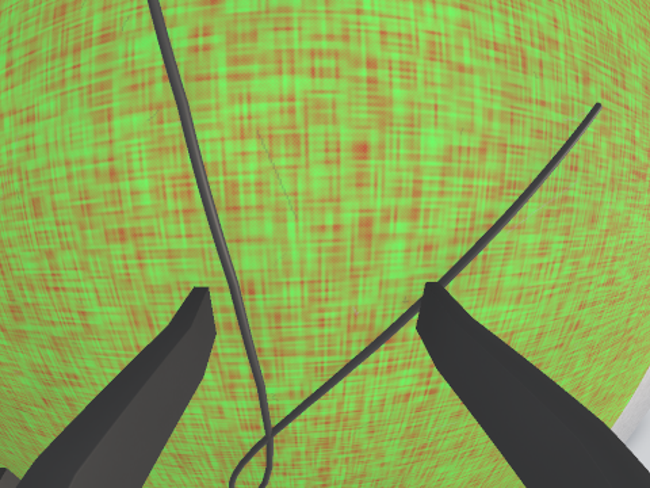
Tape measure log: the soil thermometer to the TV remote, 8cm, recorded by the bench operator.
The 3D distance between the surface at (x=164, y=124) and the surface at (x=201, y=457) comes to 16cm.
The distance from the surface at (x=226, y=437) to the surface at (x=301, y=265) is 10cm.
